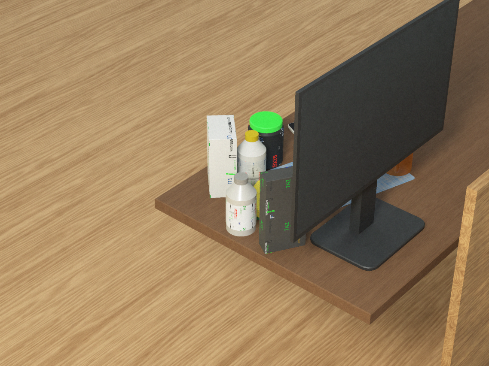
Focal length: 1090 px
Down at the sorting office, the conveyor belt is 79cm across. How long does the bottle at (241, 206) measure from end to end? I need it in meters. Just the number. 0.14
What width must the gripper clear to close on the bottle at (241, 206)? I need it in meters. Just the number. 0.06
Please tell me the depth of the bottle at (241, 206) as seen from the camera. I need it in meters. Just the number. 2.28
